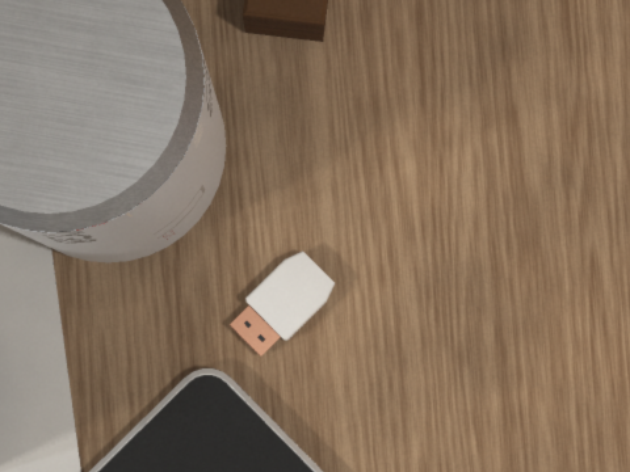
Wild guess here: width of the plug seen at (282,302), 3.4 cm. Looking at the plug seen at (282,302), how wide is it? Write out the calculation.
Distance ≈ 43.3 cm
Edge pixels: (261, 283), (302, 324)
Apparent size = √((302 - 261)² + (324 - 283)²) = 58 px
Focal length ≈ 1380 px
True size = distance × apparent size / focal length = 43.3 × 58 / 1380 = 1.8 cm
